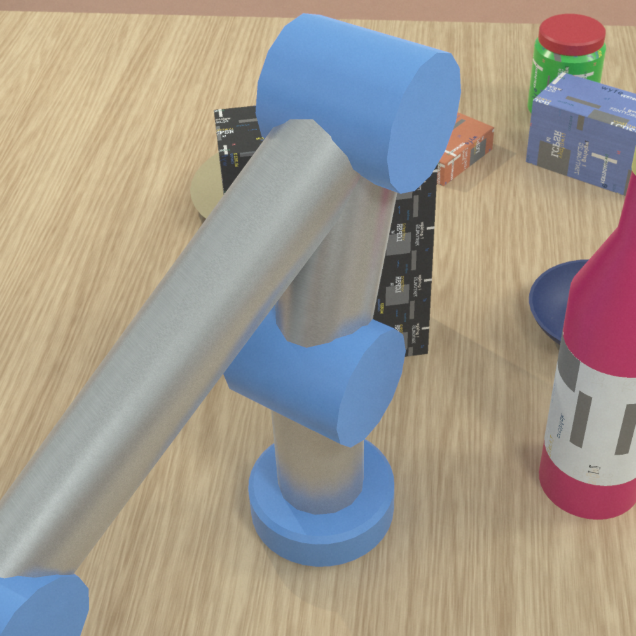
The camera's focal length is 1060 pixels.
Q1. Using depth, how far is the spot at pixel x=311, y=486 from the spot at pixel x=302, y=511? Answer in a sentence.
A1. The 3D distance between the spot at pixel x=311, y=486 and the spot at pixel x=302, y=511 comes to 32 mm.

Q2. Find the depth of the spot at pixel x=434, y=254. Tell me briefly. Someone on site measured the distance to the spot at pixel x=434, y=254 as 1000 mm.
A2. The depth of the spot at pixel x=434, y=254 is 1000 mm.

